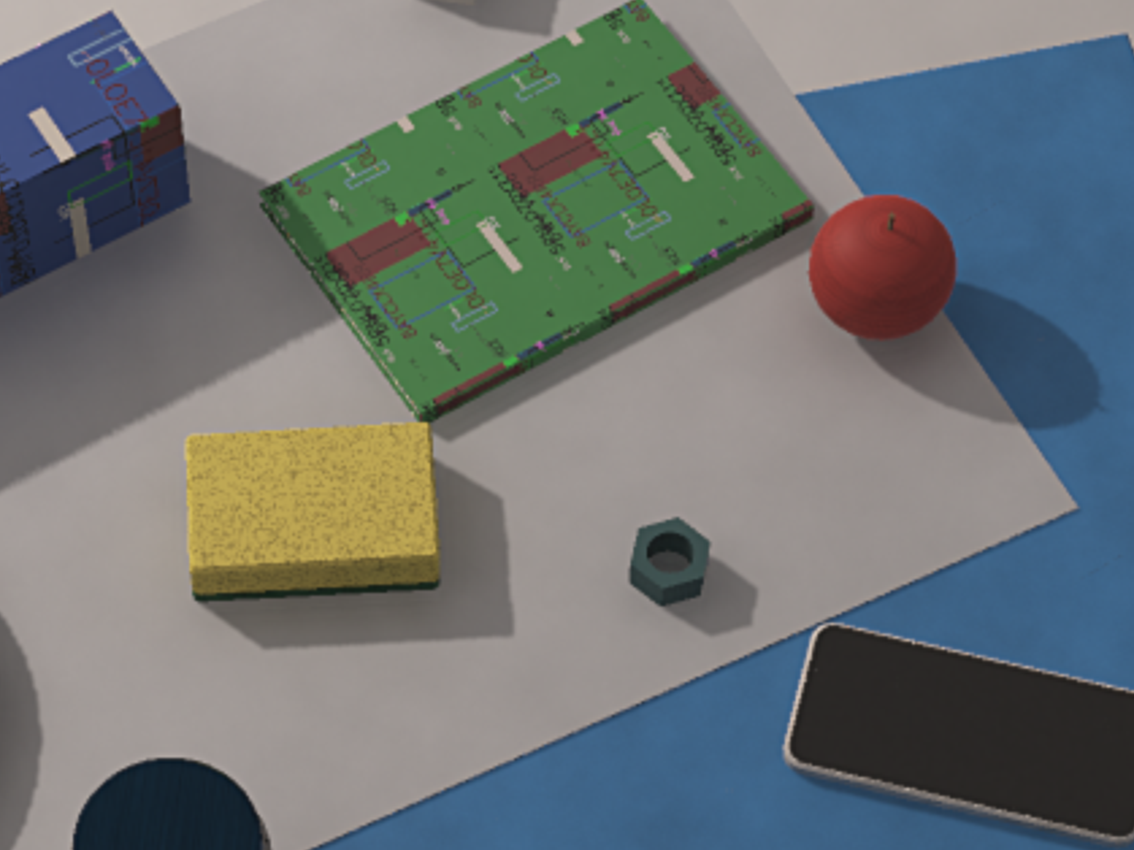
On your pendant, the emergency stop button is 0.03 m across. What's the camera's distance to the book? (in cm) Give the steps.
Actual size ≈ 21.4 cm
Endpoints: (337, 311), (727, 103)
Apparent size = √((727 - 337)² + (311 - 103)²) = 442 px
Focal length ≈ 3570 px
Distance = focal length · actual size / apparent size = 3570 · 21.4 / 442 = 172.8 cm
